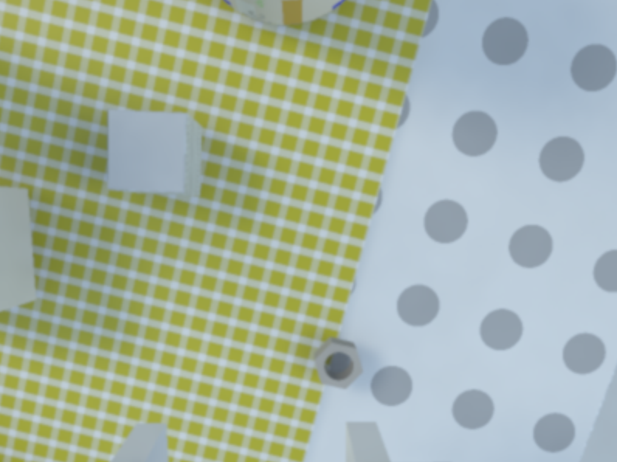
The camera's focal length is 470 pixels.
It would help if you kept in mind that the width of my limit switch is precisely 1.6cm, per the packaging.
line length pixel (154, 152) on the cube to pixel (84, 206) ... 5.5cm
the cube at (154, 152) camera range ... 17.8cm
